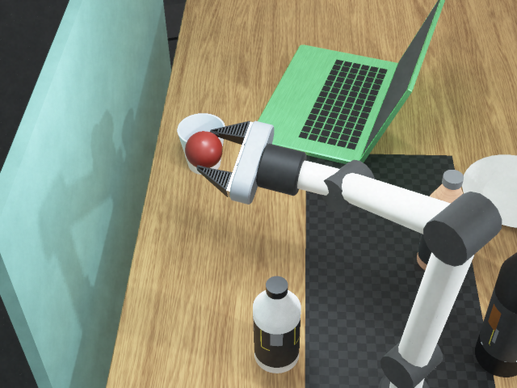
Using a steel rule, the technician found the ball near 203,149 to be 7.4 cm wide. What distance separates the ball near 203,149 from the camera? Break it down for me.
Actual span = 7.4 cm (from the question)
Opposite edges: (185, 149), (222, 149)
Apparent span = 222 − 185 = 37 px
Focal length ≈ 780 px
Depth = focal length × actual span / apparent span = 780 × 7.4 / 37 = 156.0 cm
